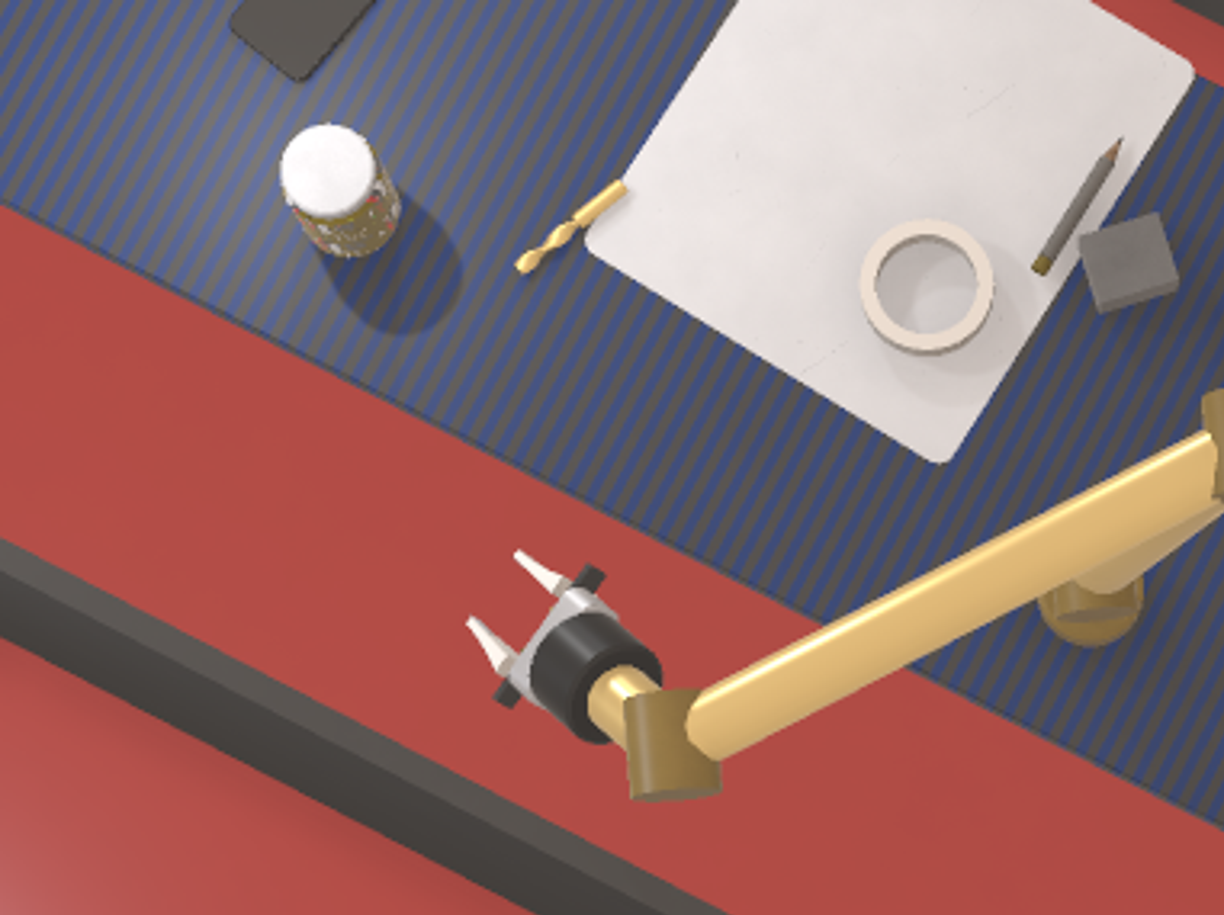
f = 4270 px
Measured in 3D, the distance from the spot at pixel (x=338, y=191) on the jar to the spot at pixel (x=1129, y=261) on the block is 58 centimetres.
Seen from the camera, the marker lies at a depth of 319 centimetres.
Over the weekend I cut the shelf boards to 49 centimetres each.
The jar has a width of 7 centimetres.
